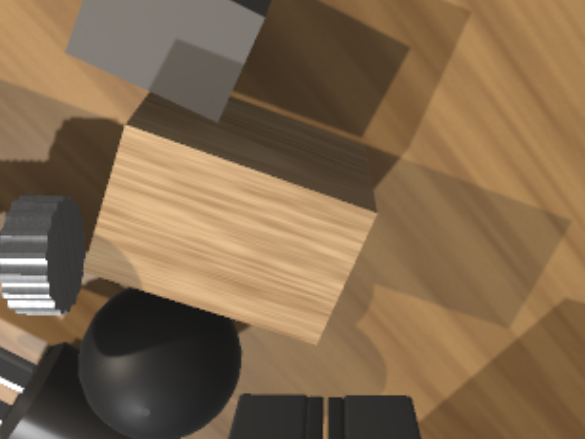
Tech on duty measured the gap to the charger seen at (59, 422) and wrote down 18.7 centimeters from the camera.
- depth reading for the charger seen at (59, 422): 18.7 centimeters
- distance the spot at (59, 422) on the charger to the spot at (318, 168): 9.4 centimeters
